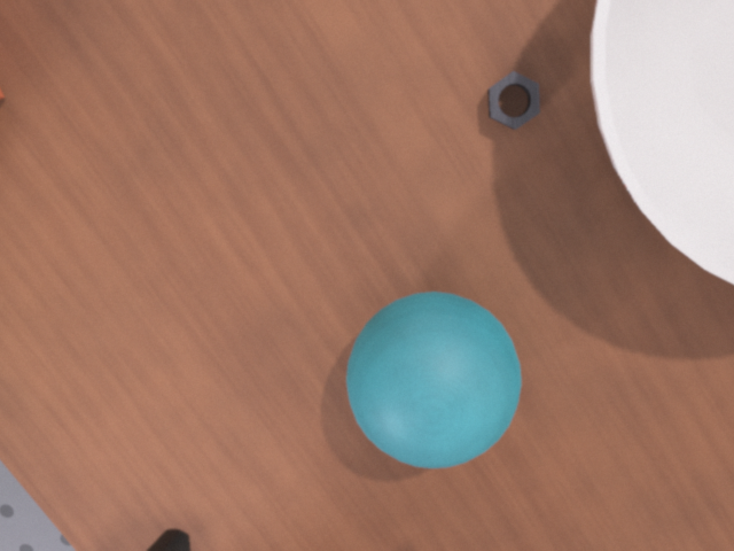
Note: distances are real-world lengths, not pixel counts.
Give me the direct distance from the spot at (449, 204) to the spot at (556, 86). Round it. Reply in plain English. Somewhere around 5 cm.
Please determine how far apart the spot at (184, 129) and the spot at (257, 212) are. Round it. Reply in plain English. That's roughly 4 cm.
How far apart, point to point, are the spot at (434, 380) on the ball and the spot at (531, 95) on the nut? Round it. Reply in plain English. It's about 10 cm.
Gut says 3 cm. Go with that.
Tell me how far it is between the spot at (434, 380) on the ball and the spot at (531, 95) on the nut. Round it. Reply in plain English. That's roughly 10 cm.
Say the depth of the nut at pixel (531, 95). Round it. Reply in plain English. The depth is 20 cm.
